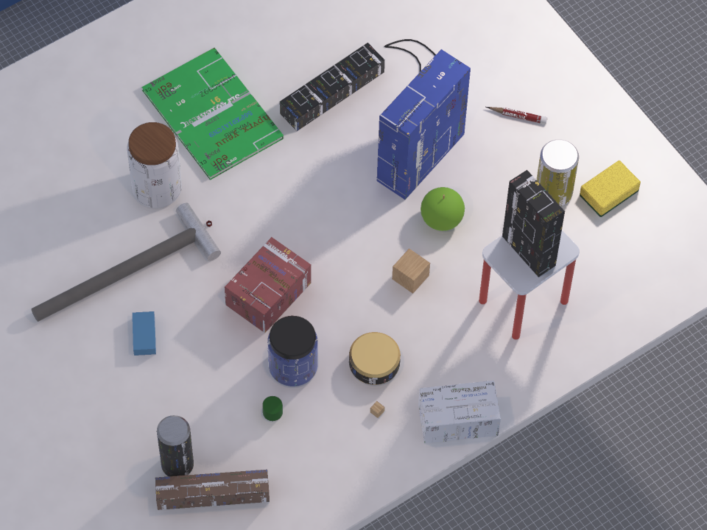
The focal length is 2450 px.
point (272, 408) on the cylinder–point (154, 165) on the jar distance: 0.46m
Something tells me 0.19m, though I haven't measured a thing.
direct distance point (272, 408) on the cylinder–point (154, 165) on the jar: 0.46m
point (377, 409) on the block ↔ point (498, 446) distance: 0.86m
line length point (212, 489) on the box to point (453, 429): 0.4m
